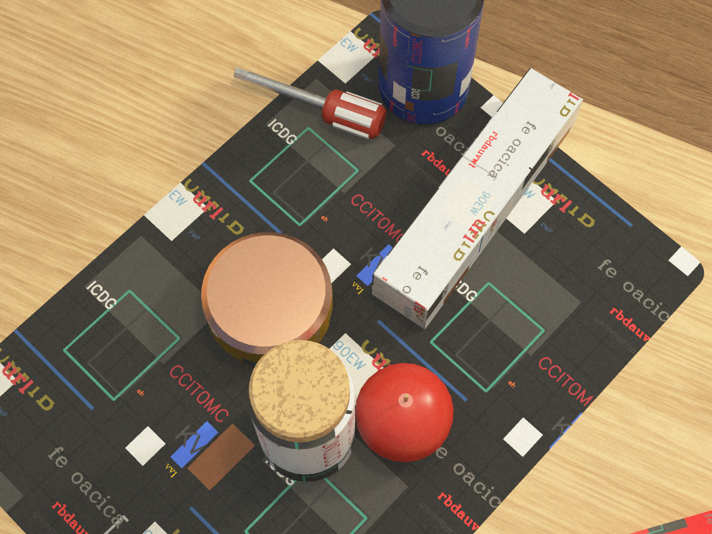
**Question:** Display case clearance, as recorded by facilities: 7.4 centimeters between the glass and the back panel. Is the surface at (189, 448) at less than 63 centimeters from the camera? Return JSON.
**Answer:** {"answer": false}

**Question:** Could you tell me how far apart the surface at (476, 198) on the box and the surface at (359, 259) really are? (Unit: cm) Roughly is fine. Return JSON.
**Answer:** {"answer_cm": 9}

